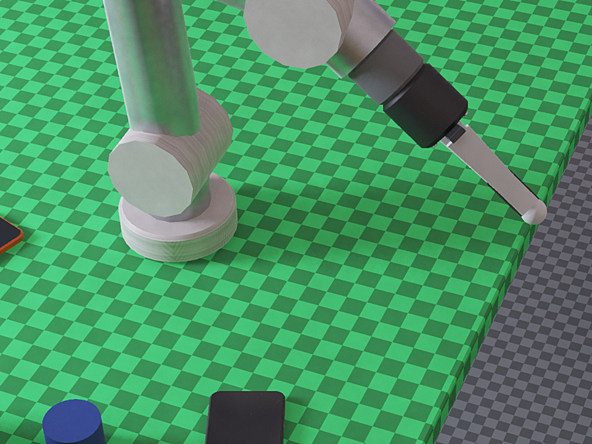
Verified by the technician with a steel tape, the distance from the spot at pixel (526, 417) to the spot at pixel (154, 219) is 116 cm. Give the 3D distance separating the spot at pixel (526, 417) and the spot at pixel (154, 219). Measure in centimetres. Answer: Between the spot at pixel (526, 417) and the spot at pixel (154, 219), the distance is 116 cm.
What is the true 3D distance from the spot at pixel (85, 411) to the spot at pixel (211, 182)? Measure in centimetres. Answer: Straight-line distance, the spot at pixel (85, 411) to the spot at pixel (211, 182): 34 cm.
